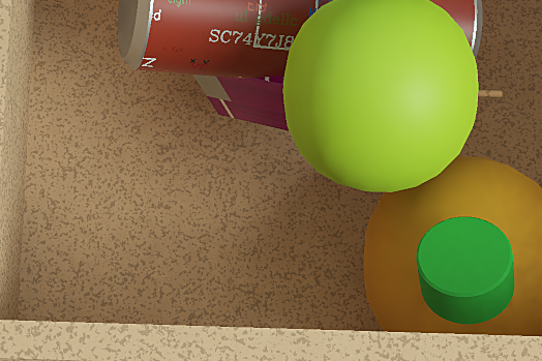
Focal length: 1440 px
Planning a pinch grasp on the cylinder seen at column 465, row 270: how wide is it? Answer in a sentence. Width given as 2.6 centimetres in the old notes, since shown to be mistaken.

The true width of the cylinder seen at column 465, row 270 is 3.1 centimetres.

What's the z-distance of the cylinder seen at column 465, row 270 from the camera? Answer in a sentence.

In camera coordinates, the cylinder seen at column 465, row 270 has a depth of 48.2 centimetres.

